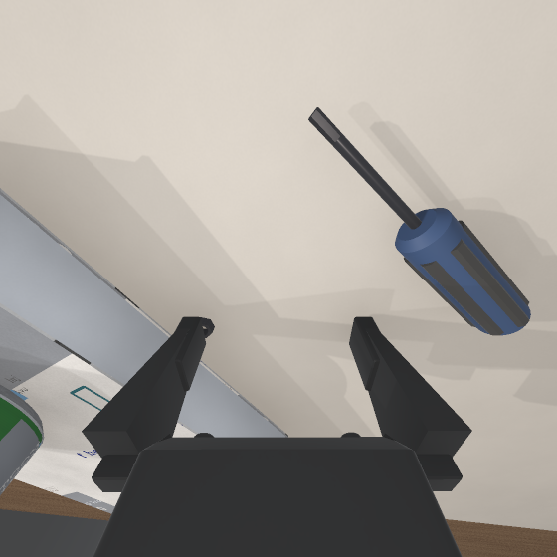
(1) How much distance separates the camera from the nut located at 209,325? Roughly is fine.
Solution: about 5 in
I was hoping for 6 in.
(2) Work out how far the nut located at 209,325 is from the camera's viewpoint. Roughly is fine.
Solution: about 5 in
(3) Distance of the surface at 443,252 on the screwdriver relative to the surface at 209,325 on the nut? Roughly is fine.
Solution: about 4 in
